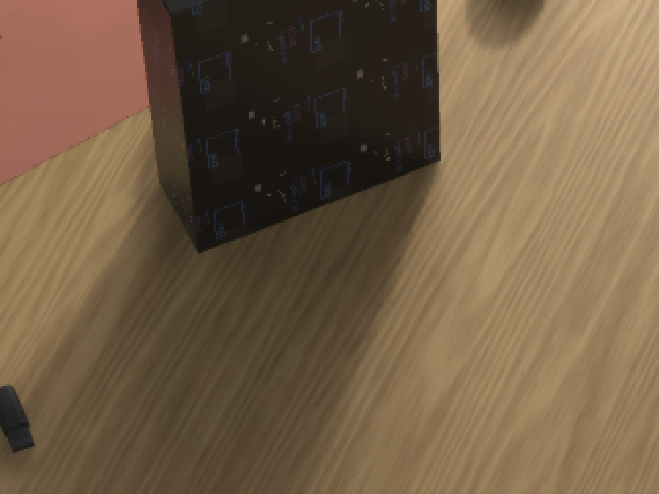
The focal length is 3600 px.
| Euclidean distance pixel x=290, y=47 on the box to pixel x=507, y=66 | 0.2 m. |
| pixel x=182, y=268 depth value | 2 m. |
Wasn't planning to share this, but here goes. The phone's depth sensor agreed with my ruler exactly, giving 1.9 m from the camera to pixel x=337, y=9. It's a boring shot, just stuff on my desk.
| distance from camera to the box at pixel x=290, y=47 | 1.9 m. |
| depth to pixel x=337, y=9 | 1.9 m. |
